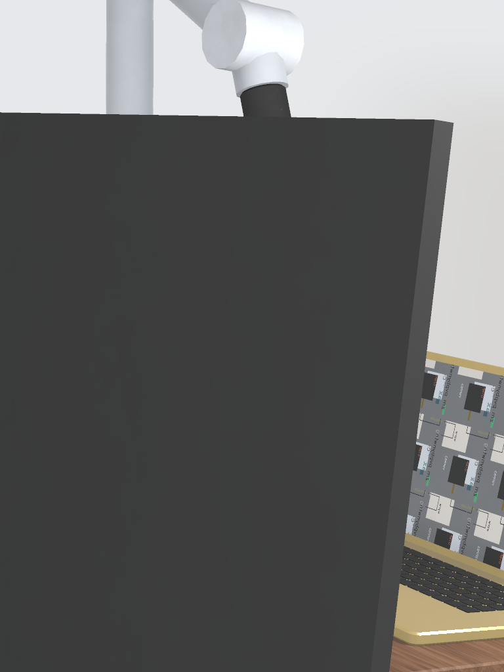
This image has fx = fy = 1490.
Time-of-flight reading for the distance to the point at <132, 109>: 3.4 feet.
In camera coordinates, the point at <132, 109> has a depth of 3.4 feet.
